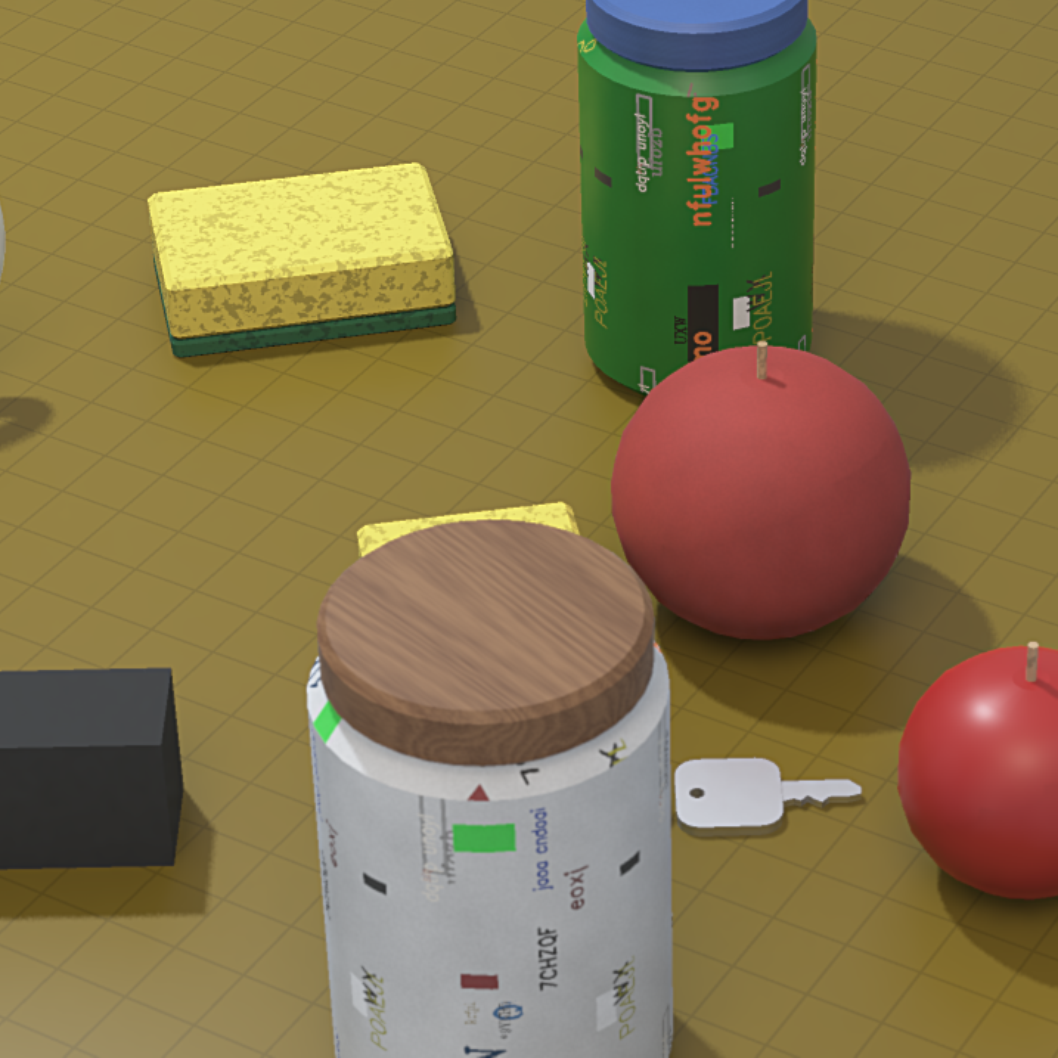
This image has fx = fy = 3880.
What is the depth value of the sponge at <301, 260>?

45 inches

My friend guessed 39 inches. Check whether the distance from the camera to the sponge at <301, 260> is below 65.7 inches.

yes

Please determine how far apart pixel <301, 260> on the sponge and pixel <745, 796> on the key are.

10.1 inches

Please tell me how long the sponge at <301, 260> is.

3.4 inches

